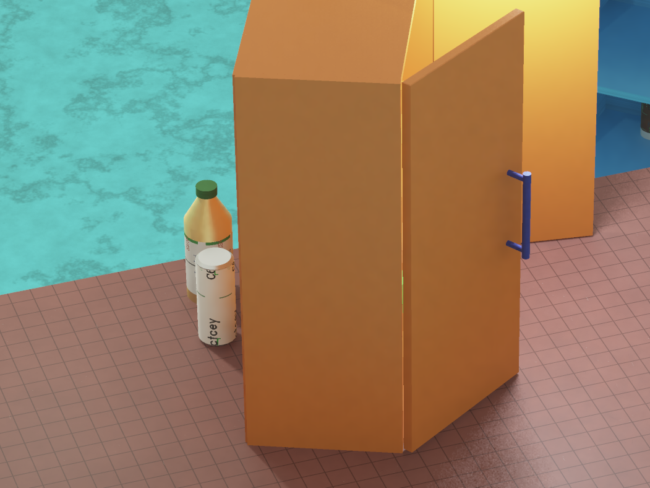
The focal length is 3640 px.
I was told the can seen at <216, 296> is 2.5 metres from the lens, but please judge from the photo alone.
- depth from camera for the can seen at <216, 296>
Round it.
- Depth: 5 metres.
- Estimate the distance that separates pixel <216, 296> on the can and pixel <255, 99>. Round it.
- It comes to 0.5 metres.
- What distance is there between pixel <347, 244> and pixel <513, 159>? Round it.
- About 0.3 metres apart.
